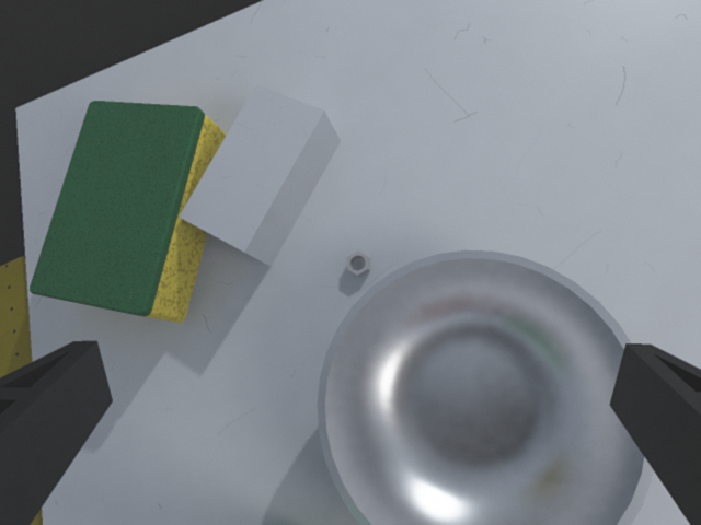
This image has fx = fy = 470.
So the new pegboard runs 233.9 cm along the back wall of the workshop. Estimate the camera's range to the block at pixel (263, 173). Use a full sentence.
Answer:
Seen from the camera, the block at pixel (263, 173) lies at a depth of 20.2 cm.
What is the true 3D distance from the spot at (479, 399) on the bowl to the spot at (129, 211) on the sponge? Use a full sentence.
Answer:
Between the spot at (479, 399) on the bowl and the spot at (129, 211) on the sponge, the distance is 17 cm.
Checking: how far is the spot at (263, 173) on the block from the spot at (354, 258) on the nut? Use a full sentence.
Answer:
Measured point to point, the spot at (263, 173) on the block and the spot at (354, 258) on the nut are 5.5 cm apart.
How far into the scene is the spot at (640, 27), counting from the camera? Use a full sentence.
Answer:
In camera coordinates, the spot at (640, 27) has a depth of 20.6 cm.
